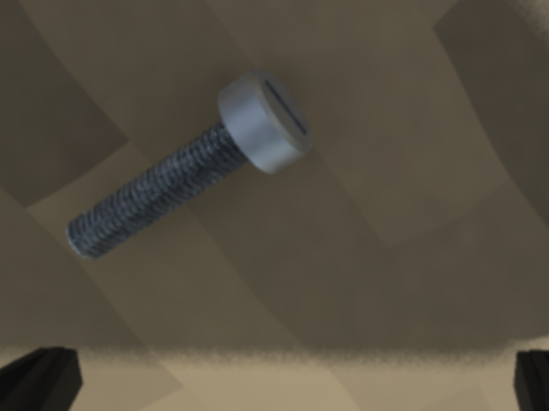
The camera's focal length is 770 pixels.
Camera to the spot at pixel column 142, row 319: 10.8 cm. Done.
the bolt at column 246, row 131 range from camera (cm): 8.2
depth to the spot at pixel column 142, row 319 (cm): 10.8
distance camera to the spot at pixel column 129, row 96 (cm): 9.3
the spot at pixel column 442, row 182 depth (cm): 9.3
